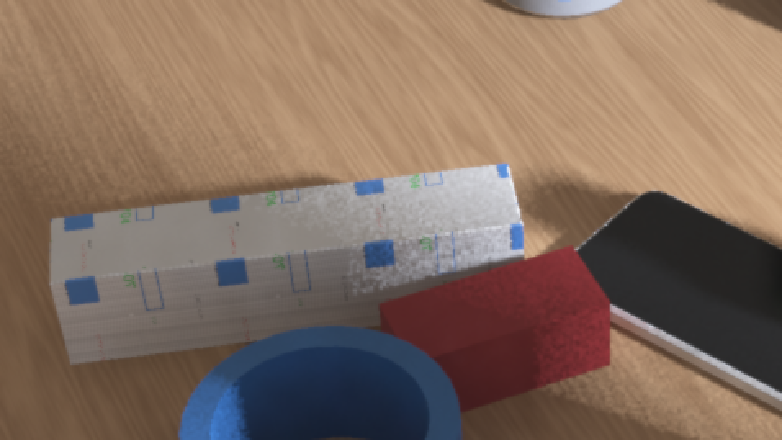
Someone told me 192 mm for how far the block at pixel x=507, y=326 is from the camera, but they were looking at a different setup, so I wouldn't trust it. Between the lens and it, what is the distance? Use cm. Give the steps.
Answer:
Real span ~ 4.7 cm
Edge pixels: (482, 273), (518, 392)
Span in the image = sqrt((518 - 482)**2 + (392 - 273)**2) = 124 px
Focal length ~ 2070 px
Distance = focal length * real span / span in the image = 2070 * 4.7 / 124 = 78.5 cm
